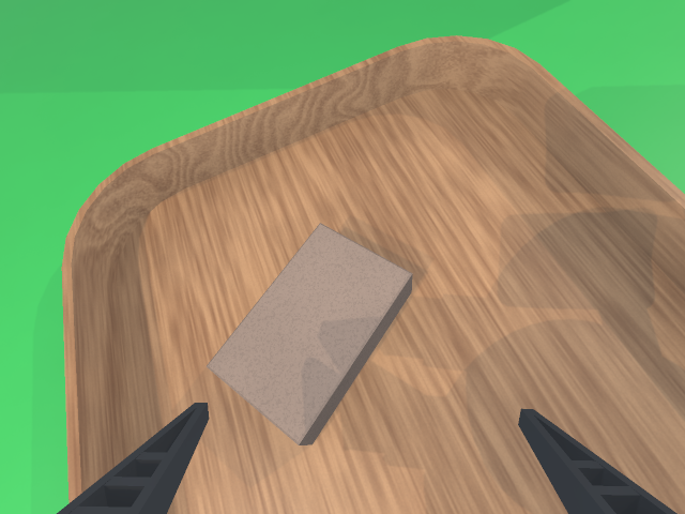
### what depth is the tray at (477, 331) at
15.3 cm

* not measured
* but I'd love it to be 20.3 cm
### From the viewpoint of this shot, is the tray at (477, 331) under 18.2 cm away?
yes

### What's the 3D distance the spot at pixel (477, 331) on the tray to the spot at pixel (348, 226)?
7.7 cm

